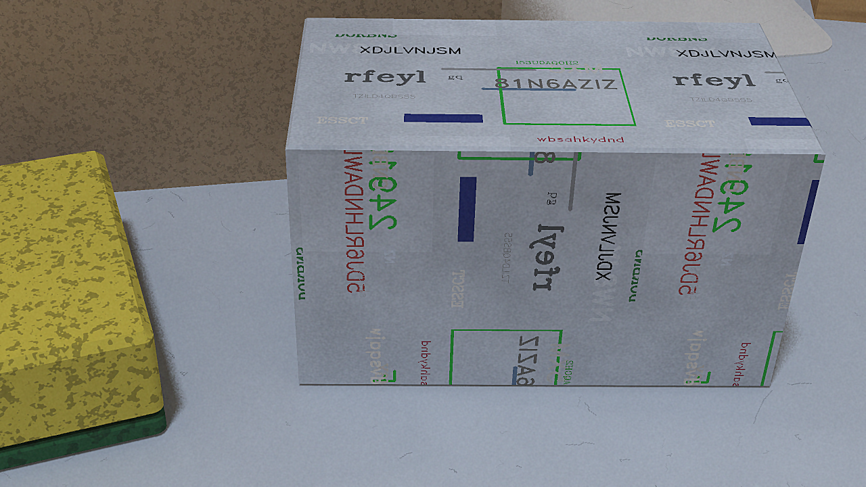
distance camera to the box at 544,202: 28.7 centimetres
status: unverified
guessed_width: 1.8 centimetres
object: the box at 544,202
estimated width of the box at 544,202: 12.1 centimetres
